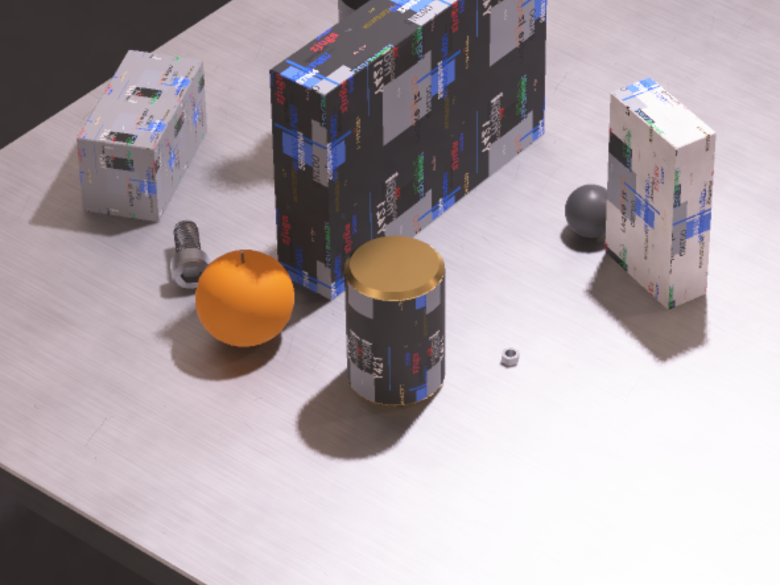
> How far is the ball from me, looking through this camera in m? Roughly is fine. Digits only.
2.5
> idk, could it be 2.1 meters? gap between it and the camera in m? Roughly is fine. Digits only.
2.5
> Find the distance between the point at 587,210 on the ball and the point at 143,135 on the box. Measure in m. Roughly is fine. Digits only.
0.4
